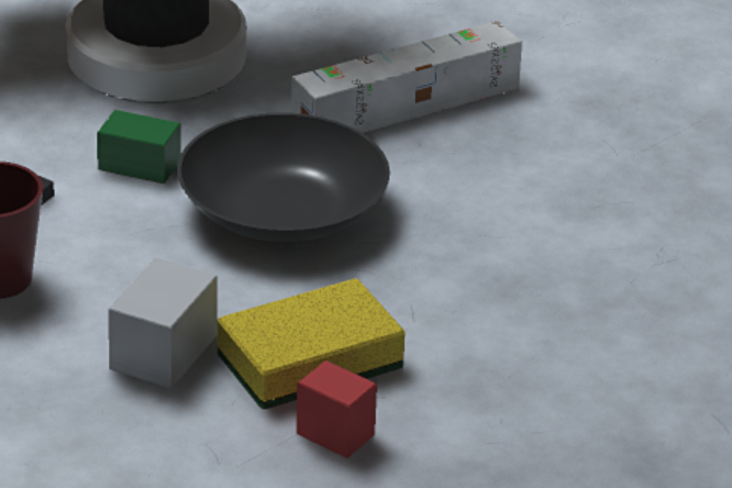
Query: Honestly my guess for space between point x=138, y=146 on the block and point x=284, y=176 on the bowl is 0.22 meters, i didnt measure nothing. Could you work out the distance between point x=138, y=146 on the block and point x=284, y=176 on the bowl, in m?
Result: 0.11 meters
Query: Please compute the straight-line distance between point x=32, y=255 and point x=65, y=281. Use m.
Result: 0.04 meters
